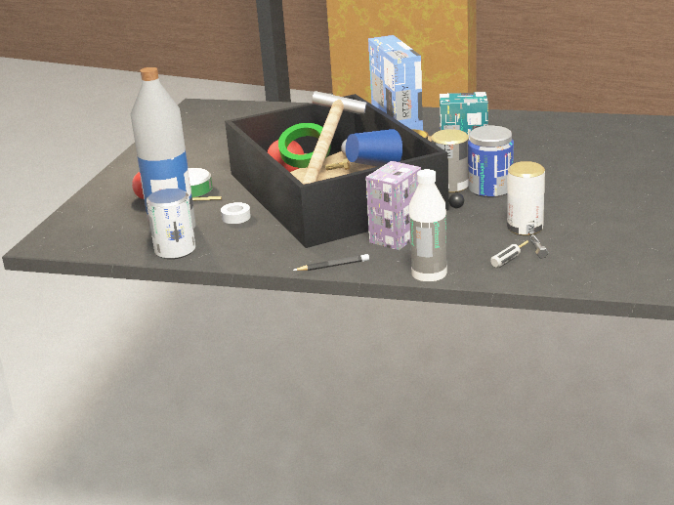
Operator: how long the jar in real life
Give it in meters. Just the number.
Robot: 0.14
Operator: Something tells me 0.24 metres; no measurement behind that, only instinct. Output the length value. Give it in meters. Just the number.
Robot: 0.14
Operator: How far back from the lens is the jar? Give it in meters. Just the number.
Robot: 2
